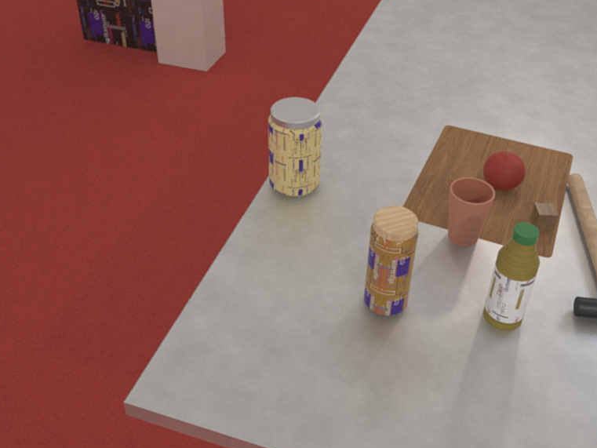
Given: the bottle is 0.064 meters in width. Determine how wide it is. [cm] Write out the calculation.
Physical span = 6.4 cm (from the question)
Answer: 6.4 cm
